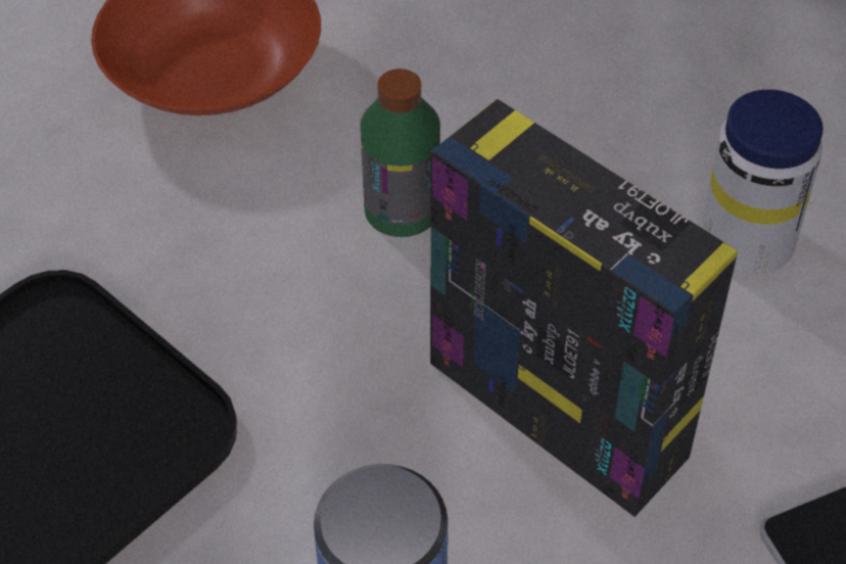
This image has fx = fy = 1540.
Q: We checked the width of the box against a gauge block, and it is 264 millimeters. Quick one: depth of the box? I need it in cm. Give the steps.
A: Physical size = 26.4 cm (as stated)
Endpoints: (430, 222), (704, 395)
Size in the image = √((704 - 430)² + (395 - 222)²) = 324 px
Depth = focal length · physical size / size in the image = 1540 · 26.4 / 324 = 125.5 cm
